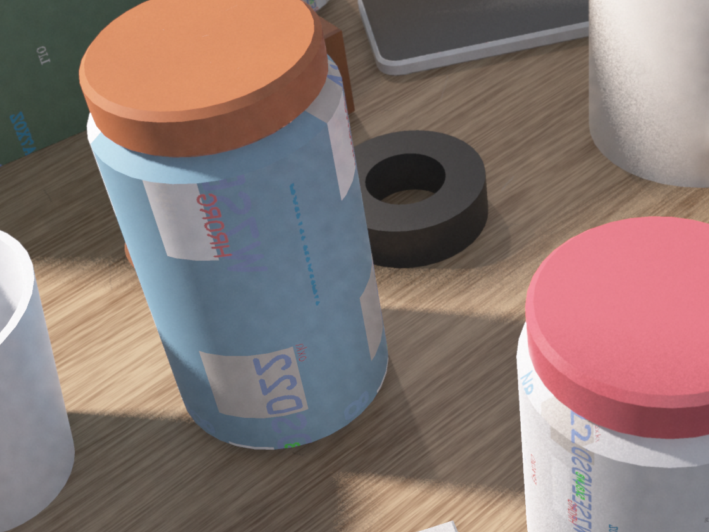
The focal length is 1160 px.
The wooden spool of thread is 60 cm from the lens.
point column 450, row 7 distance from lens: 57 cm
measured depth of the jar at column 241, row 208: 31 cm
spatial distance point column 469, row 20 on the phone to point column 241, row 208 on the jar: 28 cm
